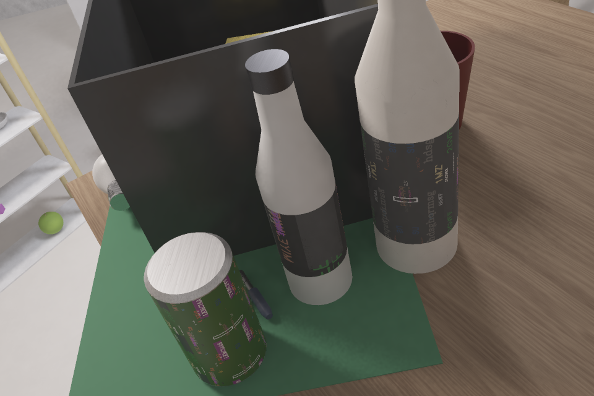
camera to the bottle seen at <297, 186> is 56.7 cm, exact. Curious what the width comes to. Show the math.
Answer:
Distance from the camera = 56.7 cm (your figure)
Opposite edges: (258, 184), (332, 170)
Size in the image = √((332 − 258)² + (184 − 170)²) = 75 px
Focal length ≈ 560 px
Physical size = distance from the camera × size in the image / focal length = 56.7 × 75 / 560 = 7.6 cm
